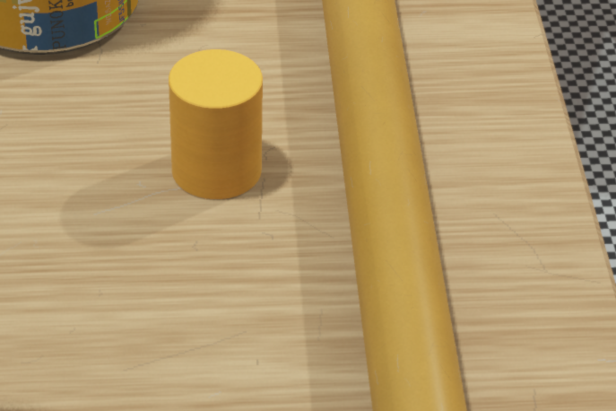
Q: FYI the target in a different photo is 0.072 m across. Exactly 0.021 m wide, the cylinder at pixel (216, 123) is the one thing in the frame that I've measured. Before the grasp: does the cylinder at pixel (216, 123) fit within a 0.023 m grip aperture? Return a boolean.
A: True
